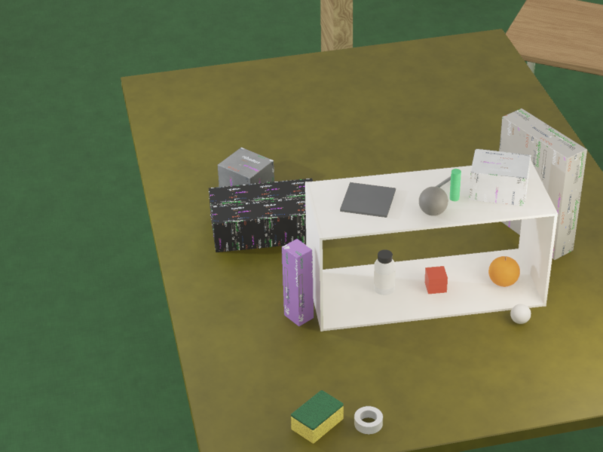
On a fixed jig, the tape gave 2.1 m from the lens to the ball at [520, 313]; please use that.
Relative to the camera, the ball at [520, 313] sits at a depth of 2.1 m.
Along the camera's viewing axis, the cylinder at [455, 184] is 2 m out.
